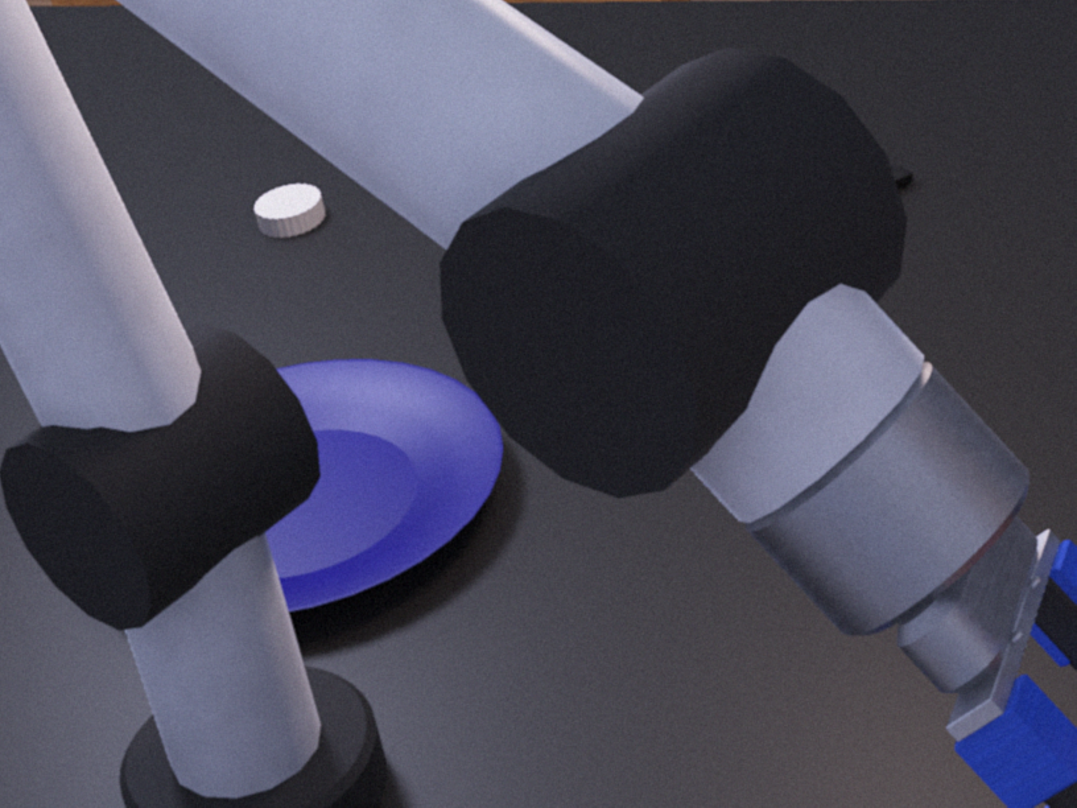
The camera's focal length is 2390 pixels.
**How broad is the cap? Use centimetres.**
5

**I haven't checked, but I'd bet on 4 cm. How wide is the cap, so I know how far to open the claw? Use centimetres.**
5

